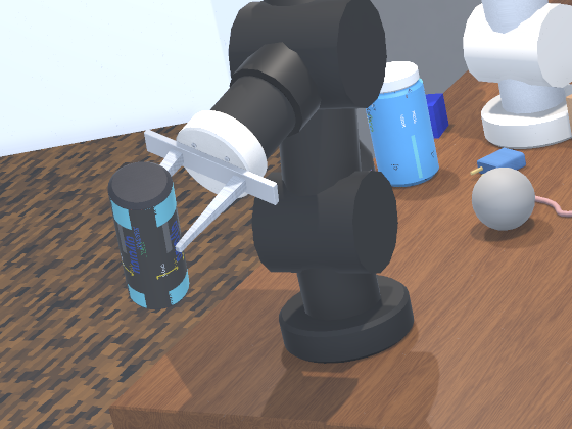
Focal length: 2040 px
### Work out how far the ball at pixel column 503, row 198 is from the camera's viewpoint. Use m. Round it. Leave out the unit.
2.1

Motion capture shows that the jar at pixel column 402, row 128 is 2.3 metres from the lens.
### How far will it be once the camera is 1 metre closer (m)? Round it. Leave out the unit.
1.3

